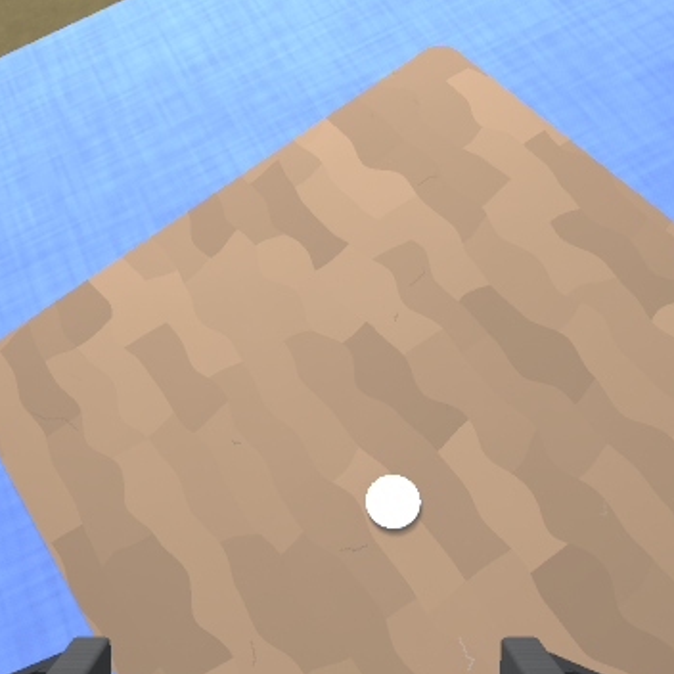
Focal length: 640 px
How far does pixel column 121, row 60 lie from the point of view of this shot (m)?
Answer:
0.357
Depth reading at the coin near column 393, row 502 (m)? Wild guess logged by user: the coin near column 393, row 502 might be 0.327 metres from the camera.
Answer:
0.233
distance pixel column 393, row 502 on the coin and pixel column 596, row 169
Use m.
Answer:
0.171
